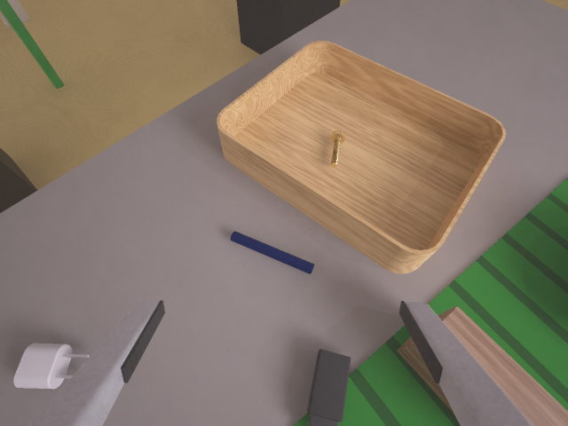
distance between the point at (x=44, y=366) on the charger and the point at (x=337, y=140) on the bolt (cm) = 29.1
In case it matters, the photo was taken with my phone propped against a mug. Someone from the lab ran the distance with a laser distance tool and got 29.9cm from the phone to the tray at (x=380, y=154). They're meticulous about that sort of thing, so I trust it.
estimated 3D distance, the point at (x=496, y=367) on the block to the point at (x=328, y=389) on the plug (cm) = 9.2
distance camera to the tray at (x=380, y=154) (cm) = 29.9
